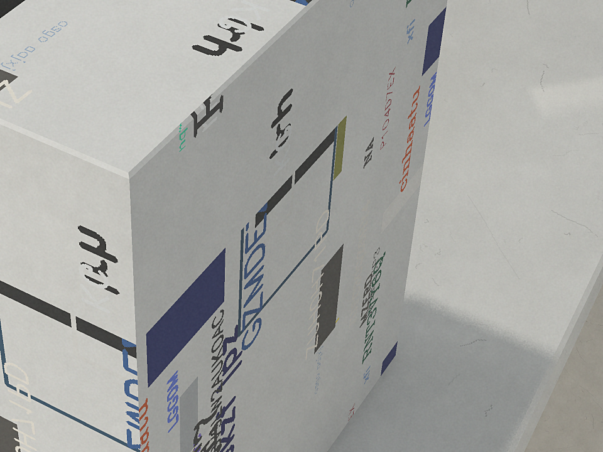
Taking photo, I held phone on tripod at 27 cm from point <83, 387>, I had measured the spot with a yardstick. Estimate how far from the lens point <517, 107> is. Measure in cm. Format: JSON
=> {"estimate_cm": 52.9}
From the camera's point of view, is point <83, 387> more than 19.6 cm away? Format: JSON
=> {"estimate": true}
